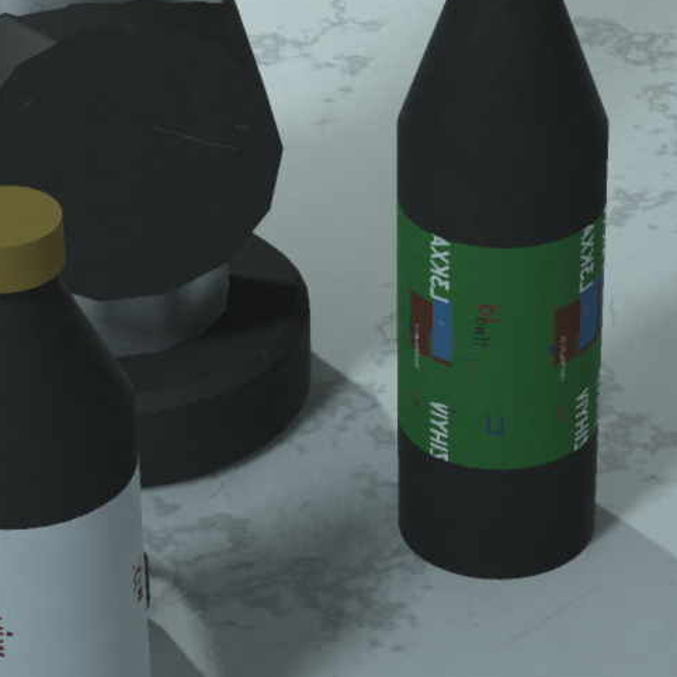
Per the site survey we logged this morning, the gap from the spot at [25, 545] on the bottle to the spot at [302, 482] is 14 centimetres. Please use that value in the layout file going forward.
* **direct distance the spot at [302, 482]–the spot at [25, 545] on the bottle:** 14 centimetres
